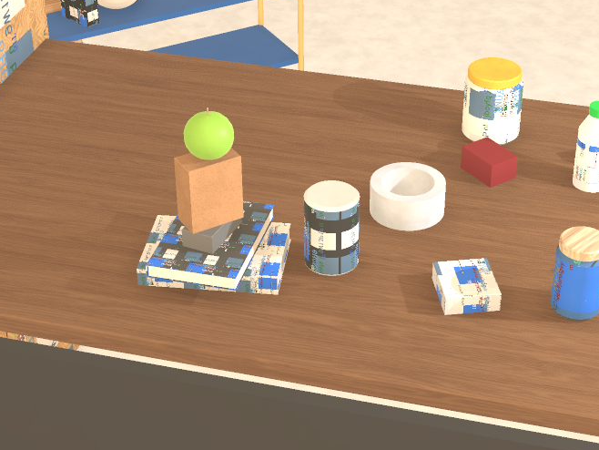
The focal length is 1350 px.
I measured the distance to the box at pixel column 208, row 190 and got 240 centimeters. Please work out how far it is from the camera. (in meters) 2.4 metres
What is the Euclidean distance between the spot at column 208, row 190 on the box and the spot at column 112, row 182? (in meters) ~0.44 metres
